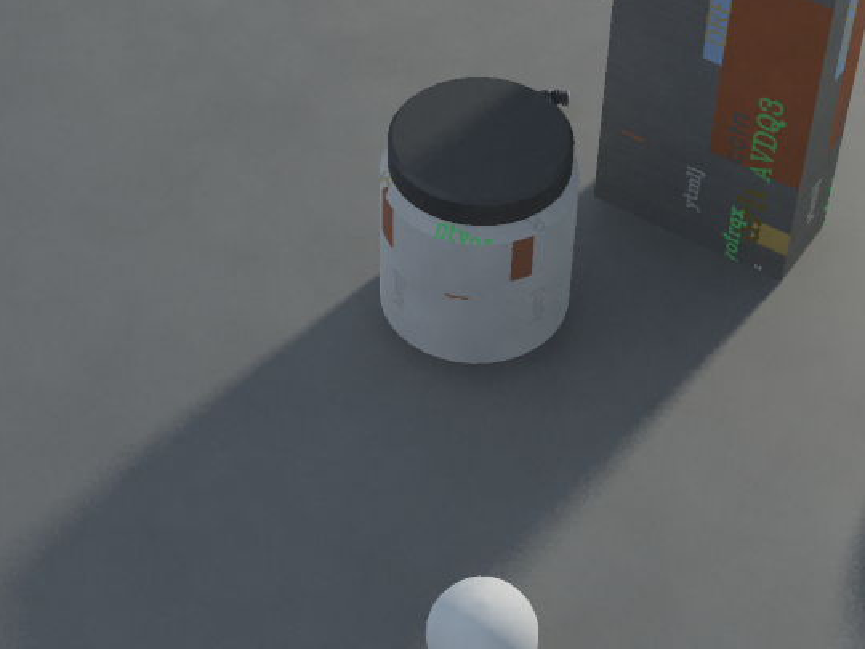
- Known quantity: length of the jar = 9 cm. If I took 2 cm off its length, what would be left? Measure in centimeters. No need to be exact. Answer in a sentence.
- It works out to 7 cm.
